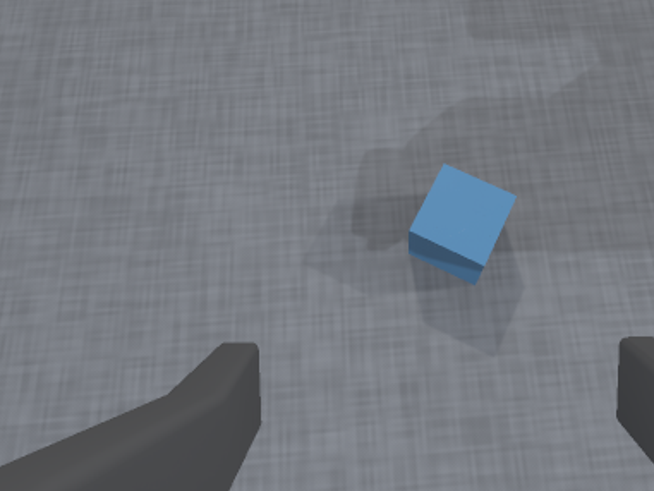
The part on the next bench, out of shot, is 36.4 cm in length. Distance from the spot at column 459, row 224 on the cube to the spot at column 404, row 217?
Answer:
4.1 cm
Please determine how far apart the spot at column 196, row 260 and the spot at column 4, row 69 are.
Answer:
14.4 cm
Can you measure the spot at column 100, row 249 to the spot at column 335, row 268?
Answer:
10.3 cm
